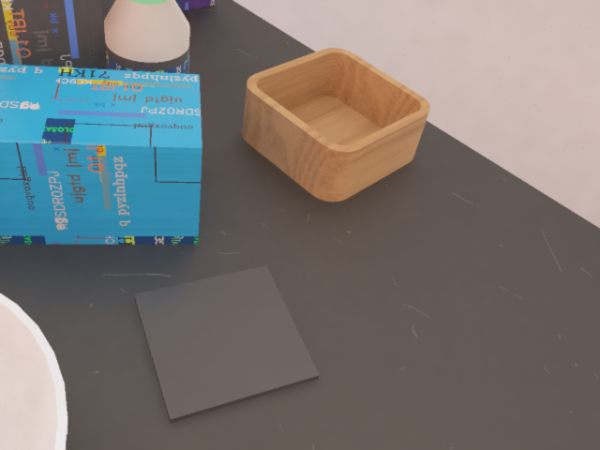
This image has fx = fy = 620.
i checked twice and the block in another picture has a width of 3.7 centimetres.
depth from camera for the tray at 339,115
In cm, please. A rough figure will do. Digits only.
46

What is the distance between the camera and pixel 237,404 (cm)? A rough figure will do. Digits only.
29

